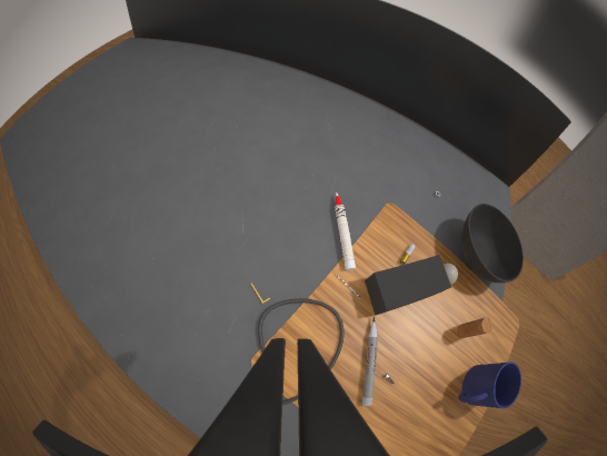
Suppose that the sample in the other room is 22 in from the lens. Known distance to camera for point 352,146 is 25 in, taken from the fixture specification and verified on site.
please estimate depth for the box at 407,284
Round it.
Around 16 in.

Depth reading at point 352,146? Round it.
25 in.

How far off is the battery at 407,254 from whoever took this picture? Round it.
Around 19 in.

